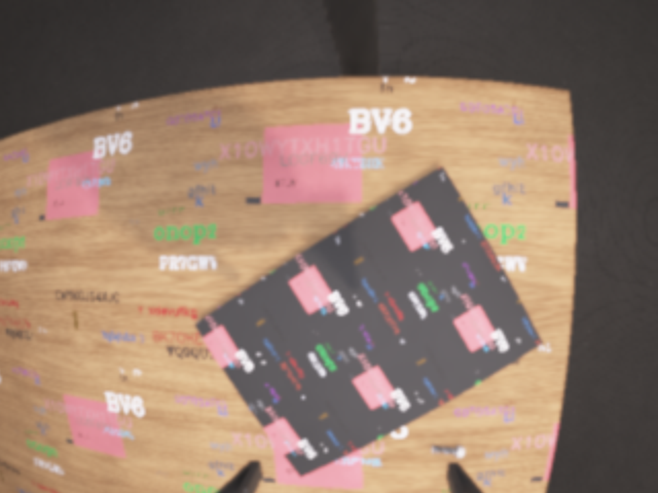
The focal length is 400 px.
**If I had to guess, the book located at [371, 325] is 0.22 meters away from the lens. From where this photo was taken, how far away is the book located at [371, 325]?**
about 0.275 meters

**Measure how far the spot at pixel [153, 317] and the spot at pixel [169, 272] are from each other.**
about 0.042 meters

